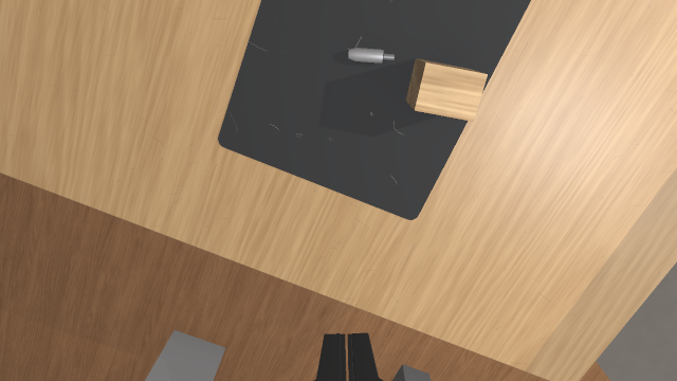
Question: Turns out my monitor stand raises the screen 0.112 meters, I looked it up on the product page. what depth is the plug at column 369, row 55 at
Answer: 0.381 meters

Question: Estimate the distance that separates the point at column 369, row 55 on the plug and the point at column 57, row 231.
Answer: 1.444 meters

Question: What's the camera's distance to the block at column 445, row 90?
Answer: 0.348 meters

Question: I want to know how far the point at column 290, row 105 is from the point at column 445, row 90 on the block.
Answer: 0.148 meters

